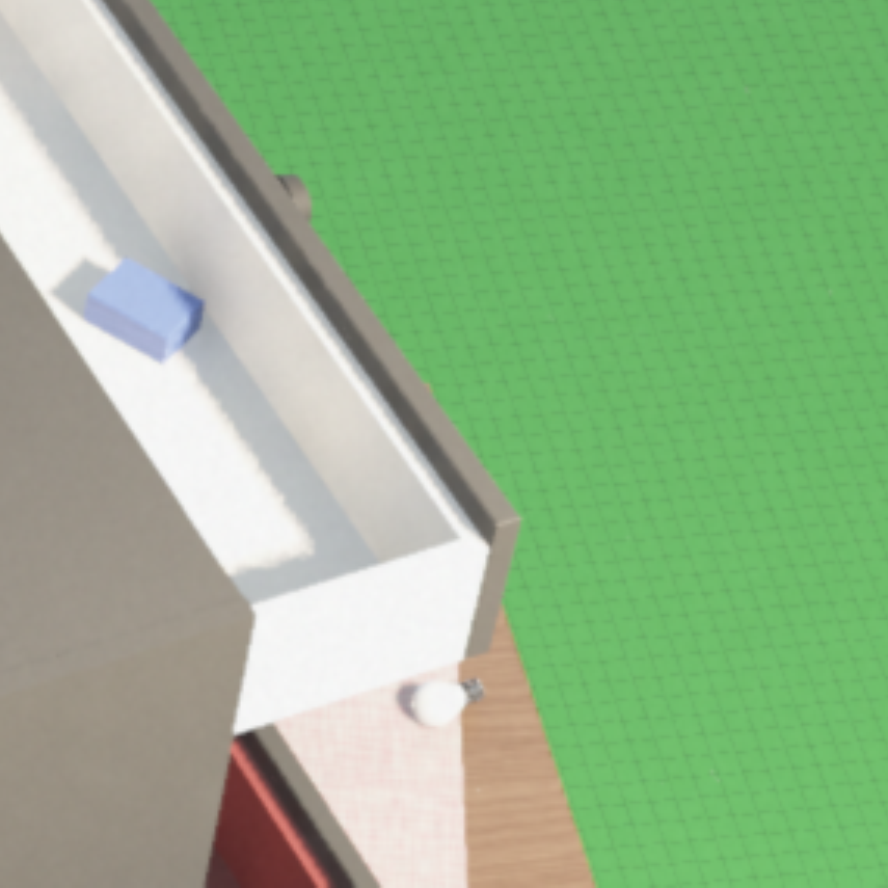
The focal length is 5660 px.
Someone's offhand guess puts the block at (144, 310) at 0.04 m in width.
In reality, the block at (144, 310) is 0.05 m wide.
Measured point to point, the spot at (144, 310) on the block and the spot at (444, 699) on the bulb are 0.48 m apart.
